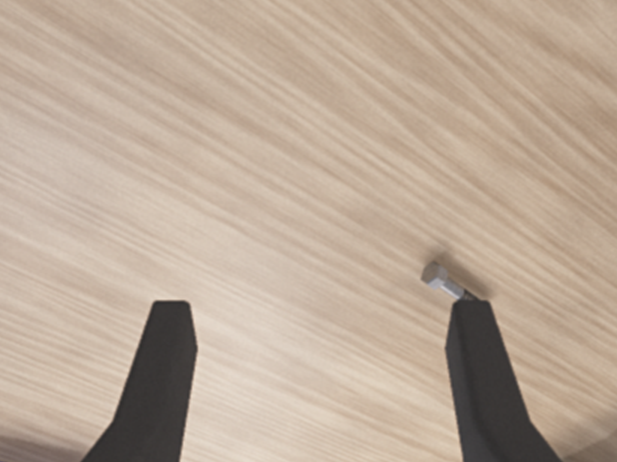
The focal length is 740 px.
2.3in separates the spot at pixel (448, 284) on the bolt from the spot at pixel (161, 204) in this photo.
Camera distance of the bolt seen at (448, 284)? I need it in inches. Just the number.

5.9

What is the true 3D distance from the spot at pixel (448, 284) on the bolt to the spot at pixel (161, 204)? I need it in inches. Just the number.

2.3

